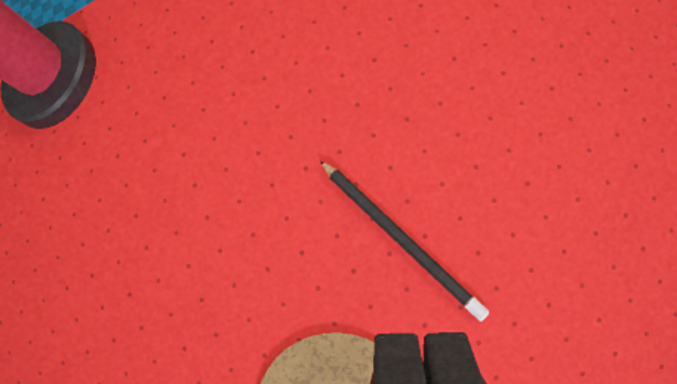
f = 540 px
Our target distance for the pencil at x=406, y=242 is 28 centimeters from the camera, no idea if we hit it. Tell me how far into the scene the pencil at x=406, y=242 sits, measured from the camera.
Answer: 32.4 centimeters.
